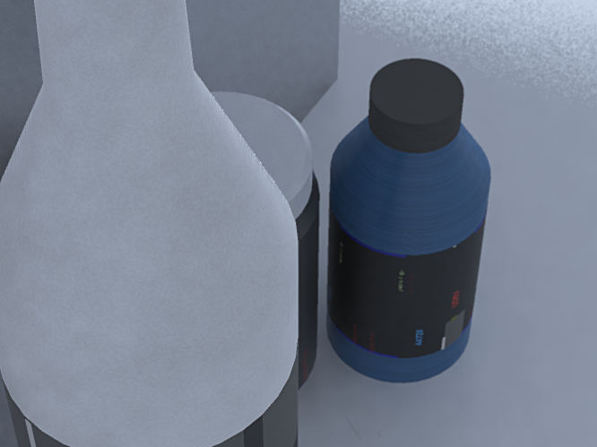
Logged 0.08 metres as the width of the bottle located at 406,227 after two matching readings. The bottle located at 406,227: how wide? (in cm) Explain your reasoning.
Actual span = 8.0 cm (given)
Answer: 8.0 cm
